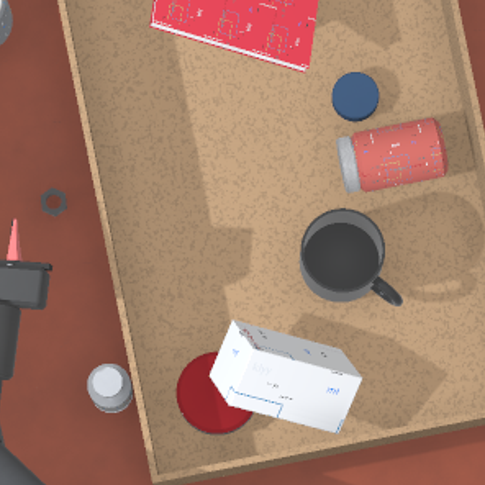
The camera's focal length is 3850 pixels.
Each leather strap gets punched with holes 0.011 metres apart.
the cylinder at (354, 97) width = 0.05 metres.
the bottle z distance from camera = 3.89 metres.
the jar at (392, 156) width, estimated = 0.06 metres.
